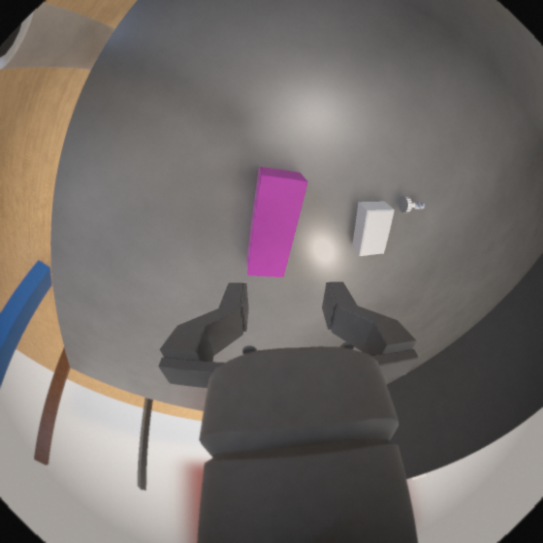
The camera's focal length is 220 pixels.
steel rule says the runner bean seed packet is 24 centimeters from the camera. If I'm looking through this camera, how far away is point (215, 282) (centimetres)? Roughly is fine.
27 centimeters.
